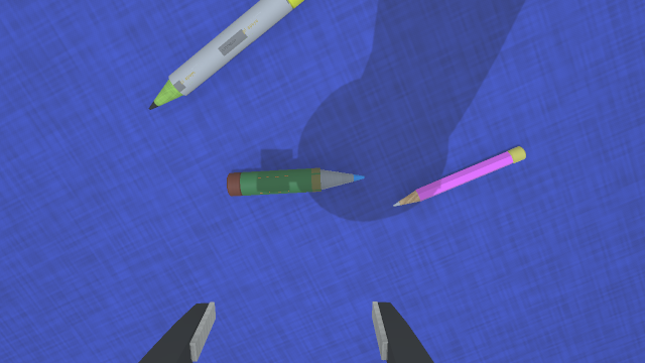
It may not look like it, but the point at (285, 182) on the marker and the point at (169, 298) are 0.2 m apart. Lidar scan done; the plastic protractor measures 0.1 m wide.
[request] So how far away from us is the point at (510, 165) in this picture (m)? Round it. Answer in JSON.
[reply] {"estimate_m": 0.38}
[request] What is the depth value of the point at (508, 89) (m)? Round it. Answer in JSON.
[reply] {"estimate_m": 0.37}
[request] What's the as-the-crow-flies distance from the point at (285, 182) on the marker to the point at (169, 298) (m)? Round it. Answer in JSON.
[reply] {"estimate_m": 0.2}
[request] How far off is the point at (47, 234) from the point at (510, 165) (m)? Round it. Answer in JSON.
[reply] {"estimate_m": 0.5}
